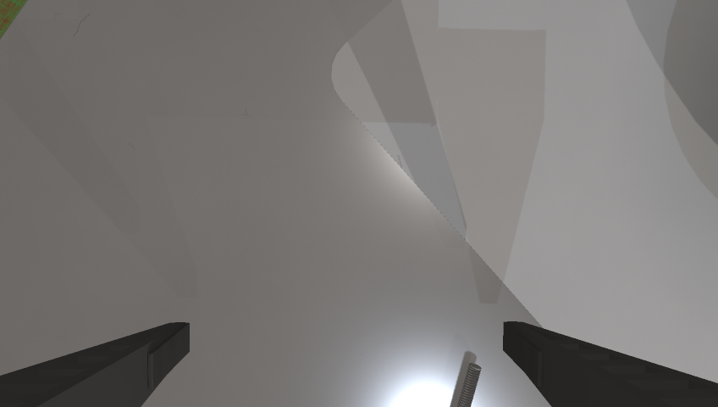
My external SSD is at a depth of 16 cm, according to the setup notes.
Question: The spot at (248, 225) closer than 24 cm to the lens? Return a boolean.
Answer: true

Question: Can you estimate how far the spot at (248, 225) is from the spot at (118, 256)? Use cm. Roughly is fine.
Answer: 5

